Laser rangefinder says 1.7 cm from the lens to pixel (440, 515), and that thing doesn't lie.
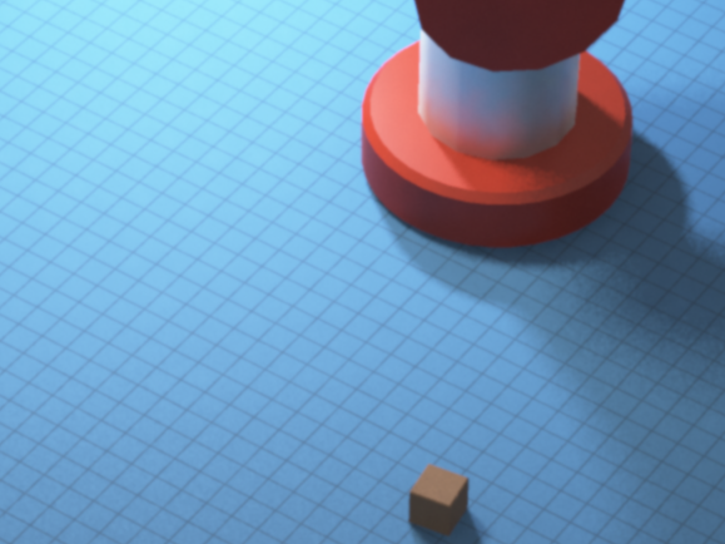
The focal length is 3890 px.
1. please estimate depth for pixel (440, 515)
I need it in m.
1.7 cm can't be right. It looks like about 1.7 m.
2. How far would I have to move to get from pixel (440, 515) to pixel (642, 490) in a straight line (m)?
about 0.1 m
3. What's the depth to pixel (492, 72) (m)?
about 1.8 m
